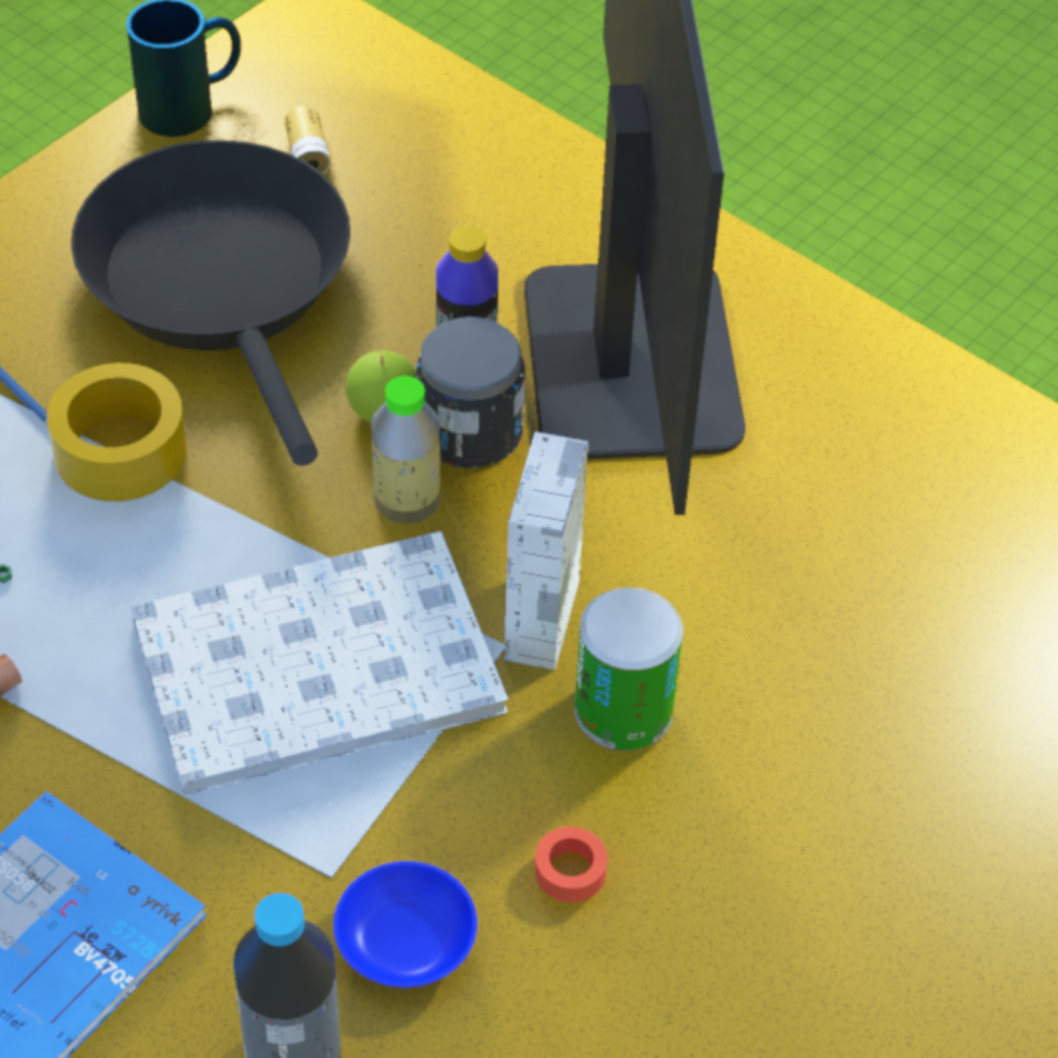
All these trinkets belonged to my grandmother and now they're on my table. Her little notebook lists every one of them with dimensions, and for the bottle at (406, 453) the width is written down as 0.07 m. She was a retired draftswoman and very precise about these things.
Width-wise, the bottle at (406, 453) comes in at 0.07 m.
